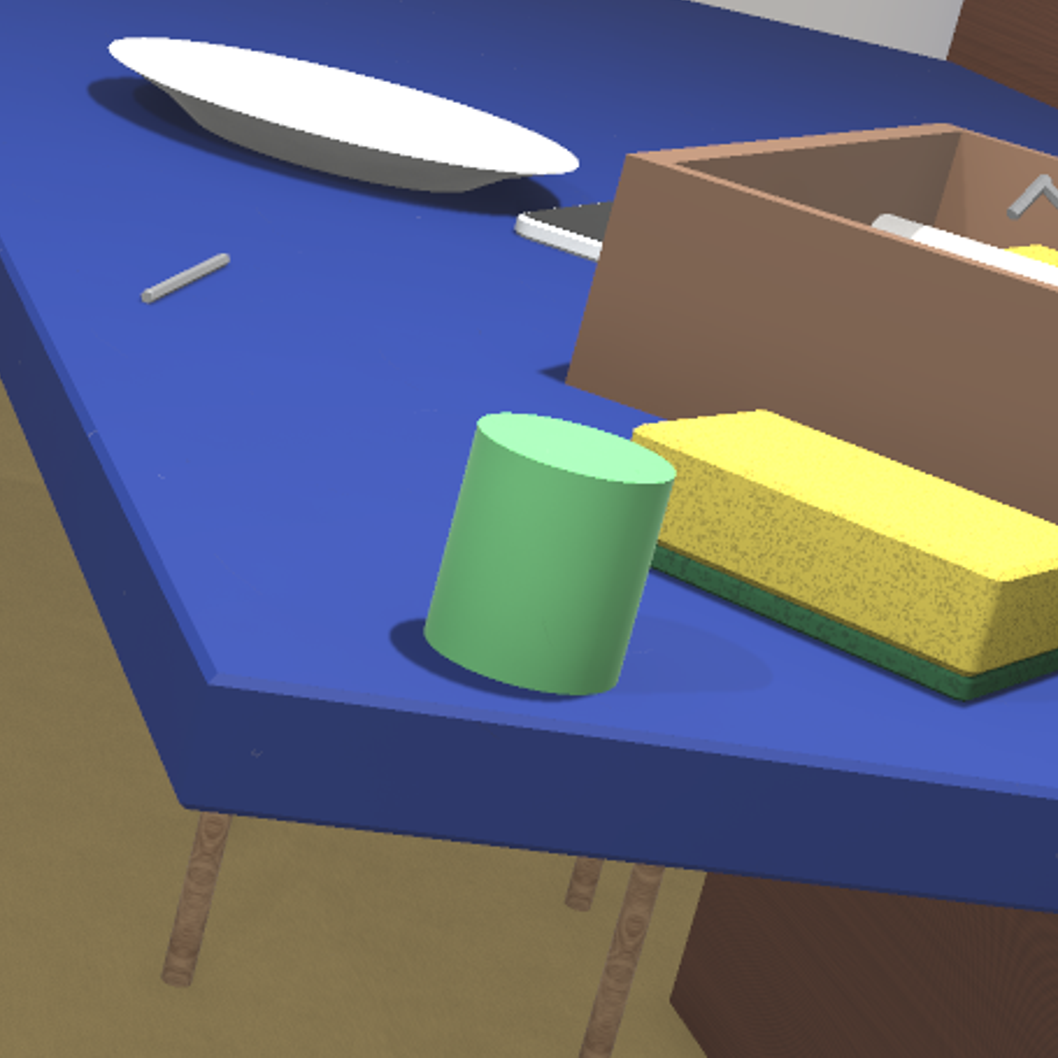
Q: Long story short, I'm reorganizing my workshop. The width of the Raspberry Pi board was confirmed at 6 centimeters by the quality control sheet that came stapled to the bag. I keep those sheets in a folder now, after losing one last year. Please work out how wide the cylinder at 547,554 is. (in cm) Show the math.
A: Distance from the camera ~ 62.1 cm
Opposite edges: (451, 528), (646, 582)
Apparent size = sqrt((646 - 451)**2 + (582 - 528)**2) = 202 px
Focal length ~ 2890 px
Physical size = distance from the camera * apparent size / focal length = 62.1 * 202 / 2890 = 4.3 cm
